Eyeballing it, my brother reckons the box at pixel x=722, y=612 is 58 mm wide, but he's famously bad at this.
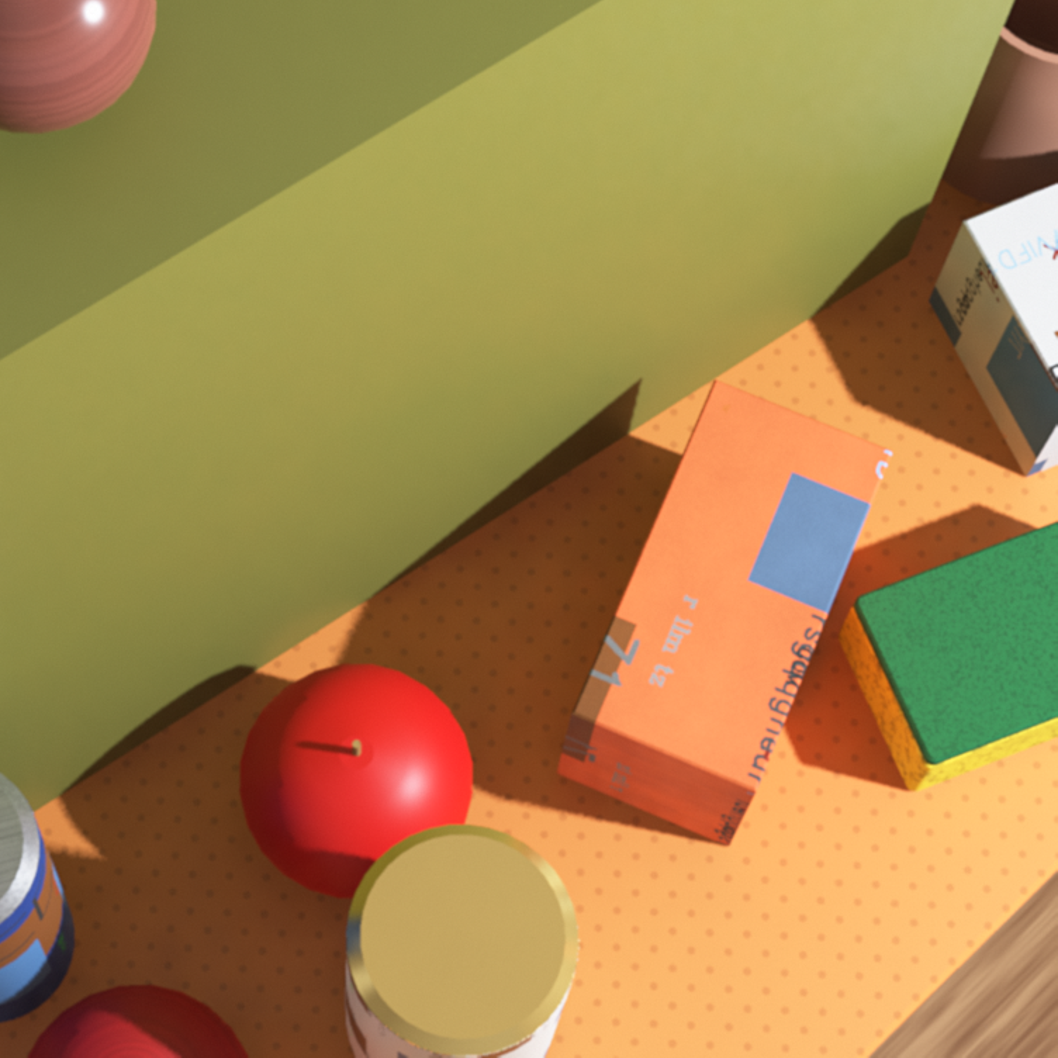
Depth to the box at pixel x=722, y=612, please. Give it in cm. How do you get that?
Physical size ≈ 6.1 cm
Edges: (630, 575), (813, 649)
Apparent size = sqrt((813 - 630)^2 + (649 - 575)^2) = 197 px
Focal length ≈ 3100 px
Depth = focal length * physical size / apparent size = 3100 * 6.1 / 197 = 96.0 cm
